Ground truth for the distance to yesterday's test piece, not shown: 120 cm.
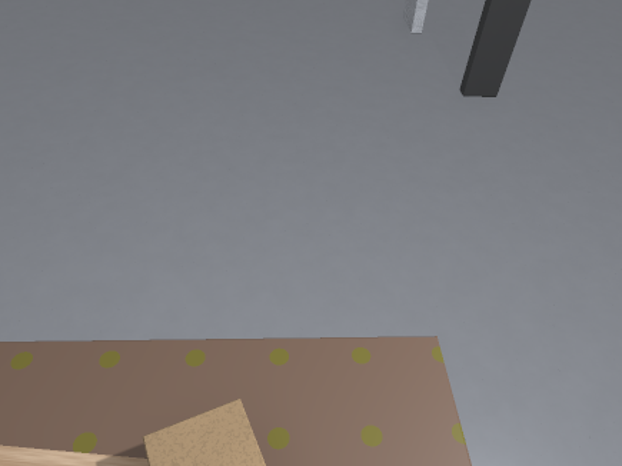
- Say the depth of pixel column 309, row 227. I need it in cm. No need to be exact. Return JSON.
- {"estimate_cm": 138}
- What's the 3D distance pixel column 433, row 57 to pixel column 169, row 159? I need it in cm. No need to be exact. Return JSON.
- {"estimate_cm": 146}
